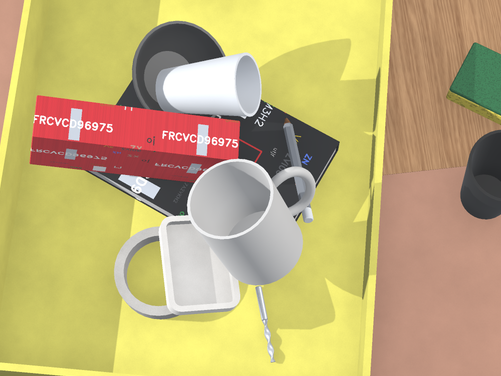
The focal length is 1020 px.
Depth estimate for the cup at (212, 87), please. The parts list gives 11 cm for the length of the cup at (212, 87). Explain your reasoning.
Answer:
Physical size = 11.0 cm (from the question)
Endpoints: (156, 84), (260, 84)
Size in the image = 260 − 156 = 104 px
Depth = focal length × physical size / size in the image = 1020 × 11.0 / 104 = 107.9 cm
